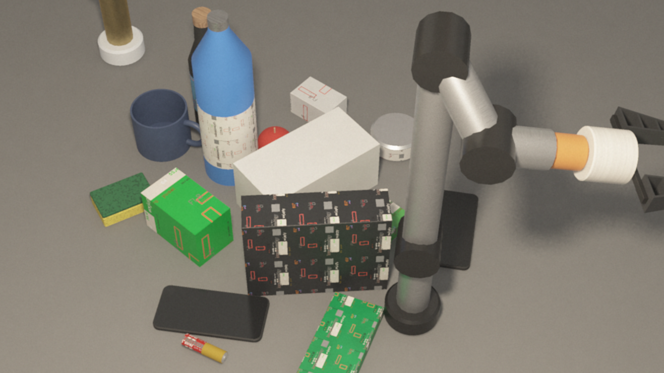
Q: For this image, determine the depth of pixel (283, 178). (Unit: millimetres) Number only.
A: 1568
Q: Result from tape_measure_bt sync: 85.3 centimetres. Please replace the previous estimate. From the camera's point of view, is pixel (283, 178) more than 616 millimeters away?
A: yes
